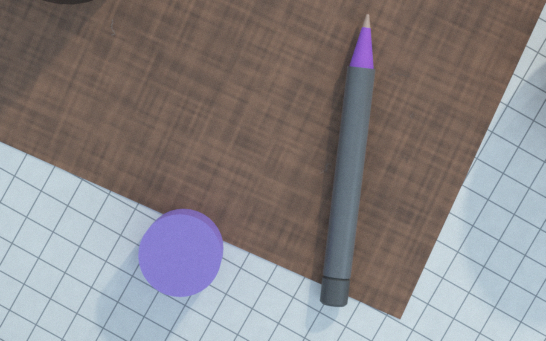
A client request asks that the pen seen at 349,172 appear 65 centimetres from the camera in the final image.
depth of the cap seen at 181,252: 50.7 centimetres.
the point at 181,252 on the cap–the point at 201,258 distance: 0.8 centimetres.
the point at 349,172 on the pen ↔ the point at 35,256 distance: 12.6 centimetres.
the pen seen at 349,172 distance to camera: 51.6 centimetres.
